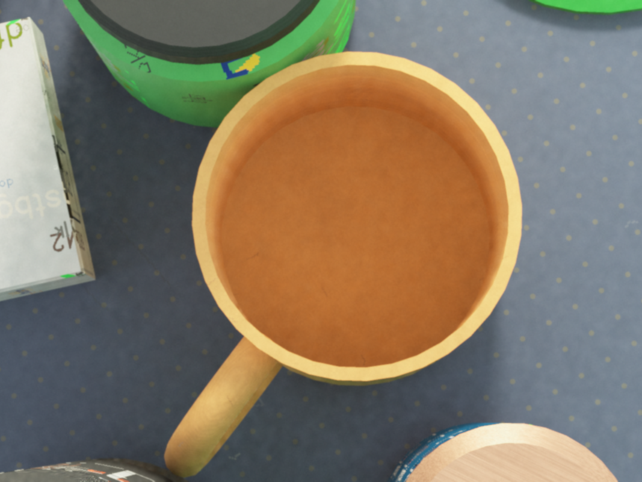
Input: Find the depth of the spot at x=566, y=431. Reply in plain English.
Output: Depth: 0.665 m.
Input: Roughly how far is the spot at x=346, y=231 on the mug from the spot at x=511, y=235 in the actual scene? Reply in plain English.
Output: That's roughly 0.087 m.
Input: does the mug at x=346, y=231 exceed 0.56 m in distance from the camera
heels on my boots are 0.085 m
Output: yes
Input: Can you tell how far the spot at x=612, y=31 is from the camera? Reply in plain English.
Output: Roughly 0.672 m.
